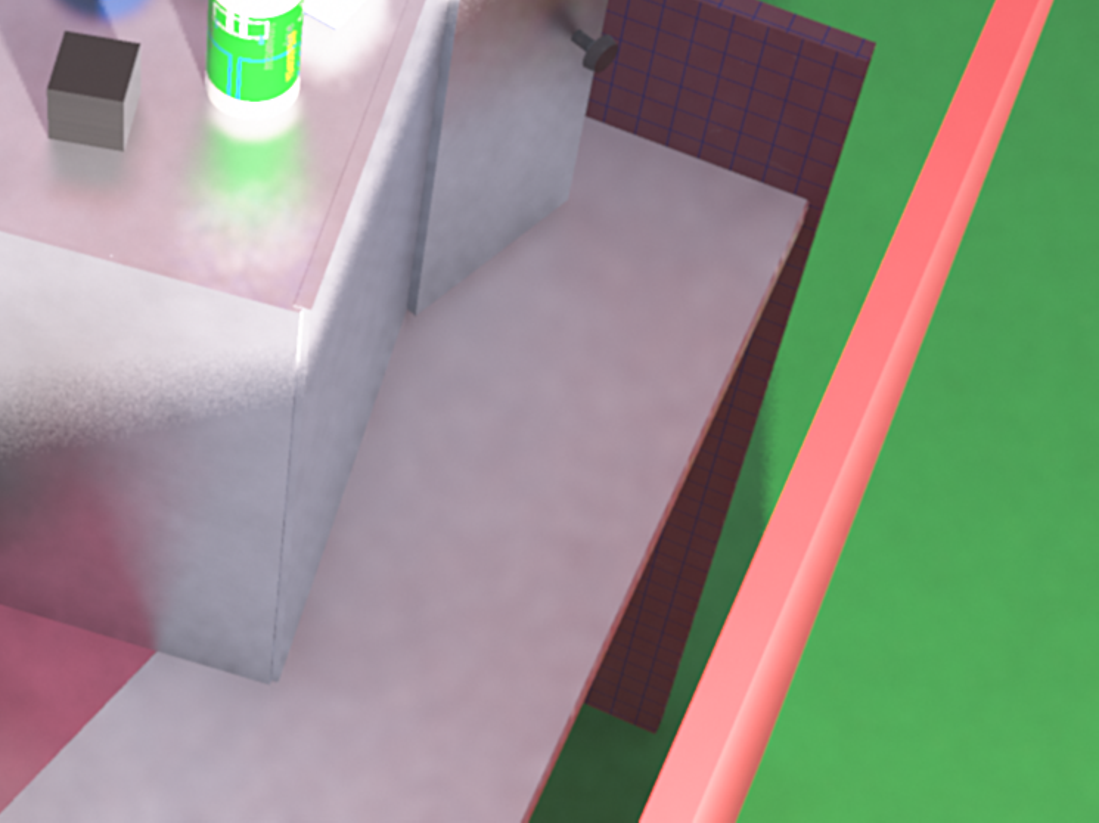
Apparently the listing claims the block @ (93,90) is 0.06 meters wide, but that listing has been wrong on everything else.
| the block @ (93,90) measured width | 0.05 meters |
